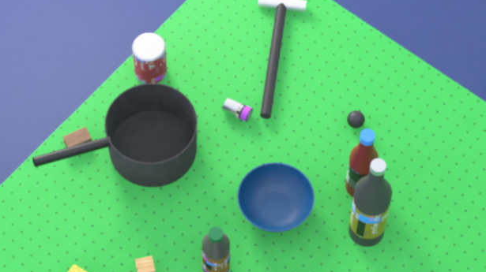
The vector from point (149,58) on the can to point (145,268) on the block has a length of 0.48 m.
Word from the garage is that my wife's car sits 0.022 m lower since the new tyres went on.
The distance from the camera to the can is 3.41 m.
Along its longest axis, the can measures 0.12 m.
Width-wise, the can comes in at 0.07 m.
